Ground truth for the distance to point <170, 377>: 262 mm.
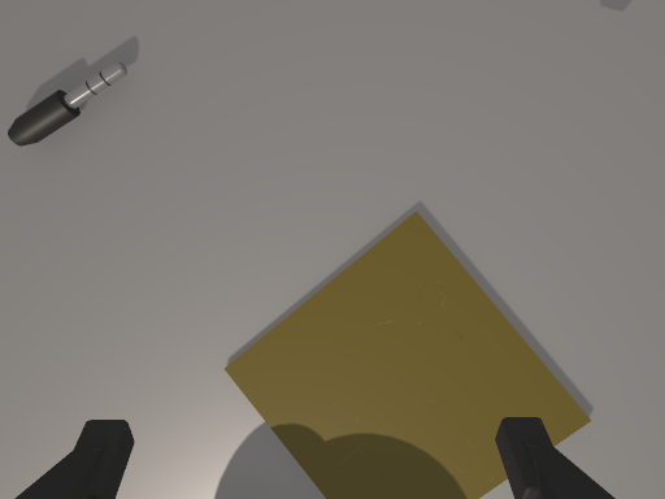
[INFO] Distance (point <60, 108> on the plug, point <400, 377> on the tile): 216 mm
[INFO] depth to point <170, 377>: 262 mm
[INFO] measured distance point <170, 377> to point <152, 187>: 100 mm
